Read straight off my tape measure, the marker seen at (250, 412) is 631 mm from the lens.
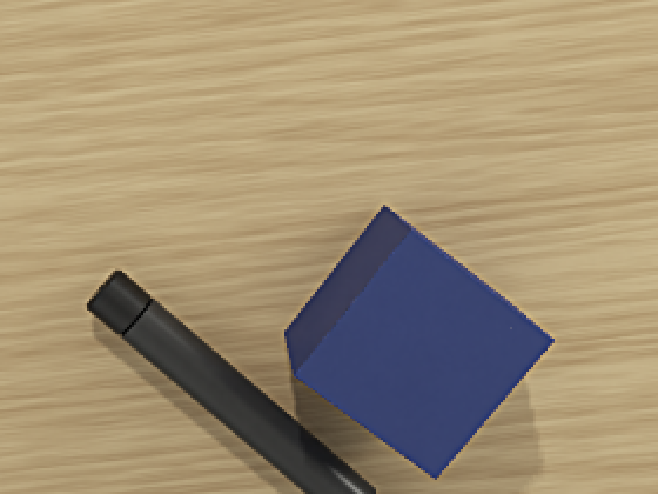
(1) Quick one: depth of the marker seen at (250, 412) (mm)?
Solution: 631 mm
